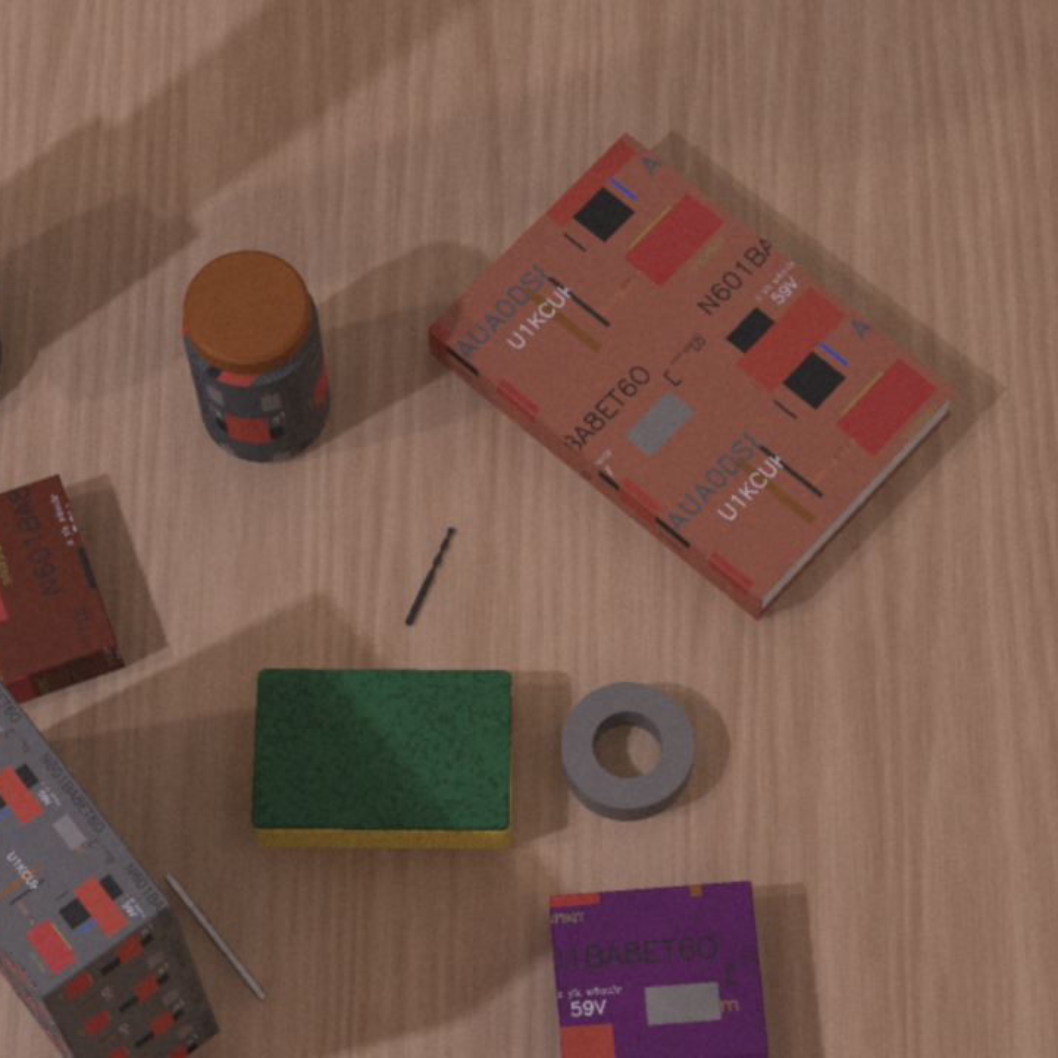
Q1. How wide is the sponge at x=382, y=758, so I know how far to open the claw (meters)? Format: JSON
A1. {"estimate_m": 0.08}

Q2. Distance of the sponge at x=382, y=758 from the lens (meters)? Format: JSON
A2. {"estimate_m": 1.54}

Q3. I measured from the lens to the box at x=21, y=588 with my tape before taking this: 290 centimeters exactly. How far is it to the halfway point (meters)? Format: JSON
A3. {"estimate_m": 1.45}

